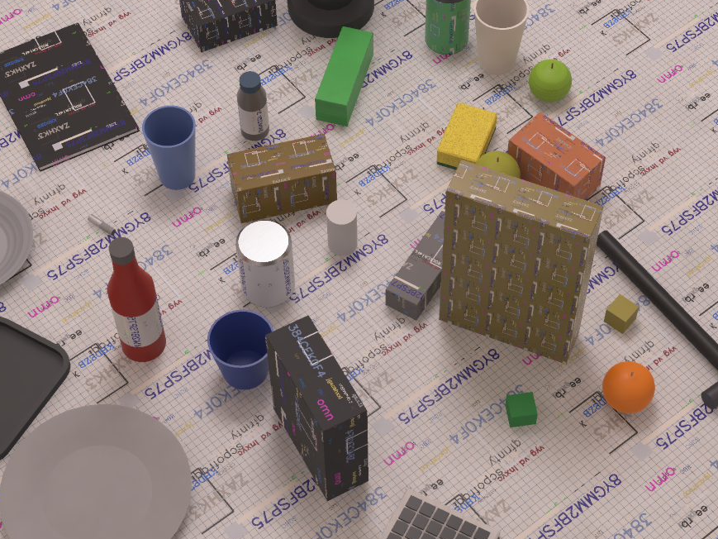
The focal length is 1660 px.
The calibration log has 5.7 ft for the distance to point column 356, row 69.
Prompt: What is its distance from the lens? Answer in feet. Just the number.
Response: 5.7

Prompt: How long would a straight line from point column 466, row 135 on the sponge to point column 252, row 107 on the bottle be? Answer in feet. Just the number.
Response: 0.7

